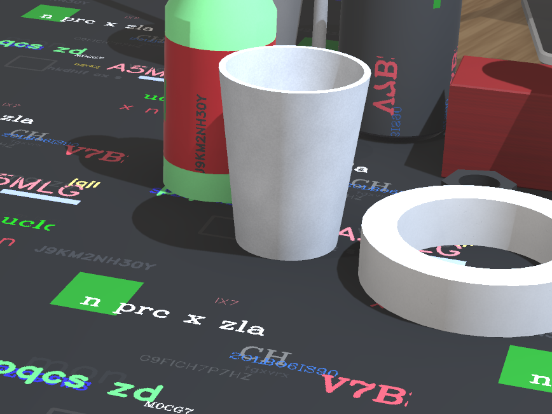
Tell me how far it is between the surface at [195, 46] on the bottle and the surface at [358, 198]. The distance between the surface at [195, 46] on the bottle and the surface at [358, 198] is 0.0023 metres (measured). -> Roughly 0.115 metres. The 0.0023 metres figure must have the wrong number or unit.
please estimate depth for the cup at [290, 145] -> around 0.661 metres
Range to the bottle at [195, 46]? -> around 0.72 metres
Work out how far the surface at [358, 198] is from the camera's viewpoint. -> around 0.761 metres
